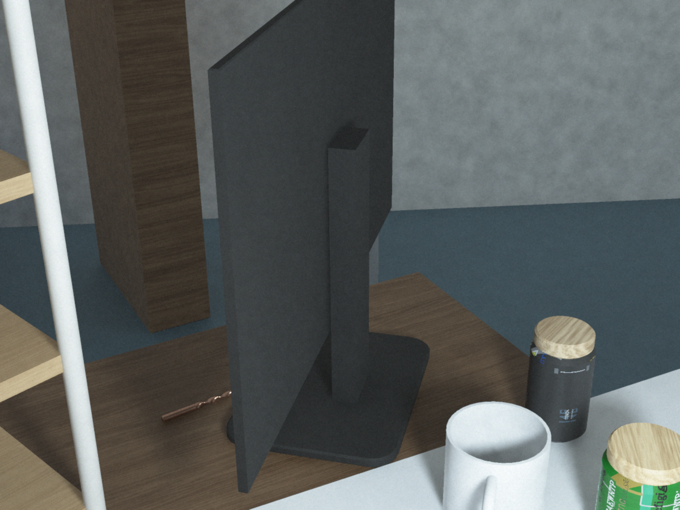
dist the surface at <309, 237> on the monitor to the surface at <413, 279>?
0.412 m

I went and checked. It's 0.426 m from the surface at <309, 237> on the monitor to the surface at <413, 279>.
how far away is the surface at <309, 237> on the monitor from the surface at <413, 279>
0.426 m

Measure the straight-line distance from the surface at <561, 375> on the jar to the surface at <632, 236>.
2.501 m

